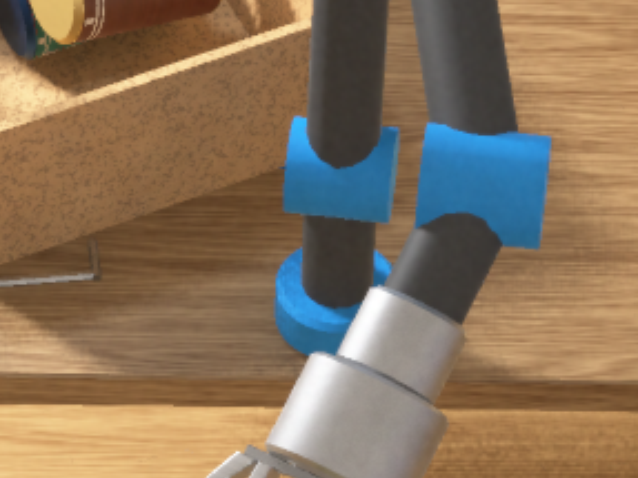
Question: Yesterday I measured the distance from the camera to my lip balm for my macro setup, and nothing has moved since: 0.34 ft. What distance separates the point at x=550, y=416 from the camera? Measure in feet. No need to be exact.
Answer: roughly 12 ft

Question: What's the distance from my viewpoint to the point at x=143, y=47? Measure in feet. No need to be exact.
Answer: roughly 10 ft

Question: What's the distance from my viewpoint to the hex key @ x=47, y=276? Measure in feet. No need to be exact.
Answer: roughly 10 ft

